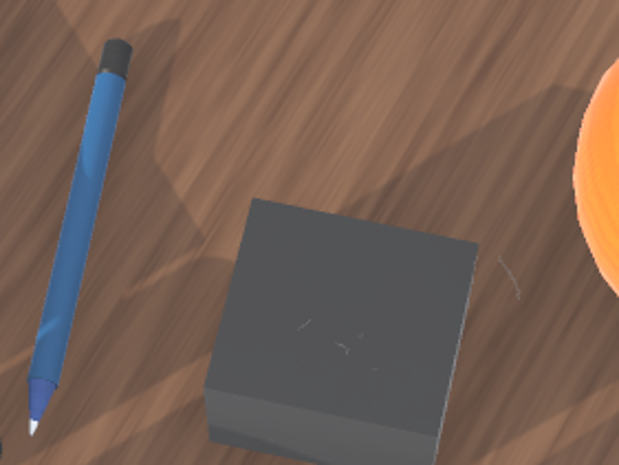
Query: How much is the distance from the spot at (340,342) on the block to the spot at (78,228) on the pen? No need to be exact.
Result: ~8 cm.
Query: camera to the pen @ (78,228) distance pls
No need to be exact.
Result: ~53 cm.
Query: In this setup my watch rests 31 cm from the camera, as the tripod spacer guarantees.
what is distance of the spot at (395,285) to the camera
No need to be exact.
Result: ~49 cm.
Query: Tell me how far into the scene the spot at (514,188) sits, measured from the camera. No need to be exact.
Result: ~54 cm.
